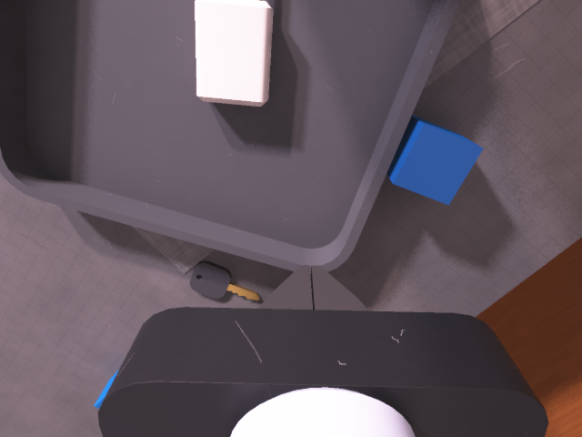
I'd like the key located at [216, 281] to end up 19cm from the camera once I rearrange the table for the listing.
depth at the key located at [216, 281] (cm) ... 23.4
